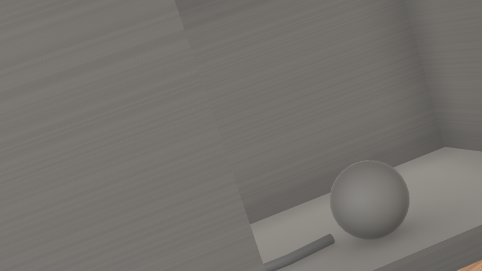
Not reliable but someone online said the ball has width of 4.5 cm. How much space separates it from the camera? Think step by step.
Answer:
True span ≈ 4.1 cm
Edges: (330, 199), (409, 199)
Span in the image = 409 − 330 = 79 px
Focal length ≈ 910 px
Depth = focal length × true span ÷ span in the image = 910 × 4.1 ÷ 79 = 47.2 cm
